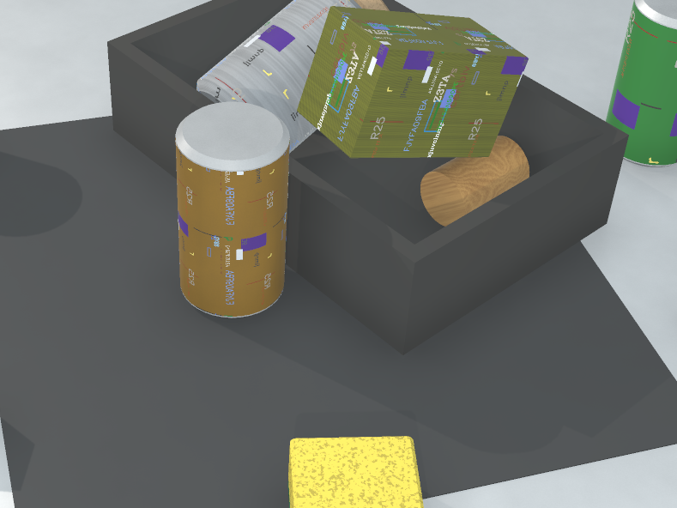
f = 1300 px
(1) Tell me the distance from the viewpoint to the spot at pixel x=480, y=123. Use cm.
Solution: 85.1
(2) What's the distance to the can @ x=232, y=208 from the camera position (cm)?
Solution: 74.2
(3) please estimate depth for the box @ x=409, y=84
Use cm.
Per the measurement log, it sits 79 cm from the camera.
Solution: 79
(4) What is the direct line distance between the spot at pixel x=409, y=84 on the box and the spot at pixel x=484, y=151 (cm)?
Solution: 9.9
